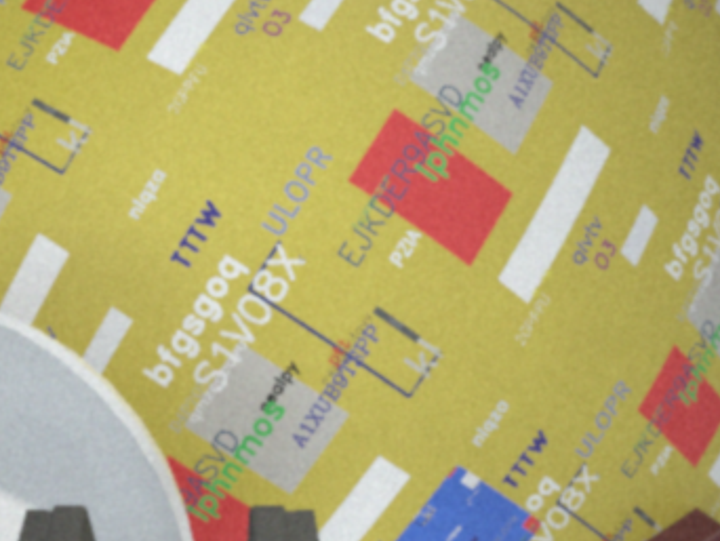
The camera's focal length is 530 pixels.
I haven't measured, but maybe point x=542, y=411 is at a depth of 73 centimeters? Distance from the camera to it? roughly 21 centimeters
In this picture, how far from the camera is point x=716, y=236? roughly 22 centimeters
